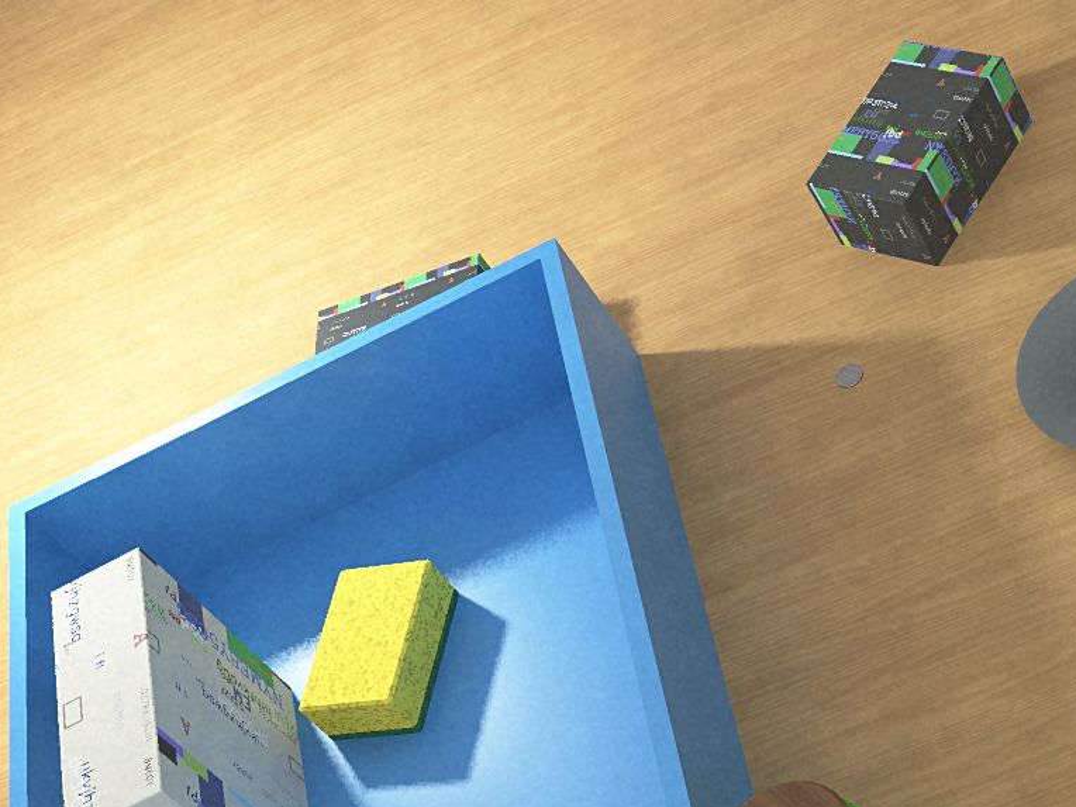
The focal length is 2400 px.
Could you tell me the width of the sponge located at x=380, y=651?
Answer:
0.08 m
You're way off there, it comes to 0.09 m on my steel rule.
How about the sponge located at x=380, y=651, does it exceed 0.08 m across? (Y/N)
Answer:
Y
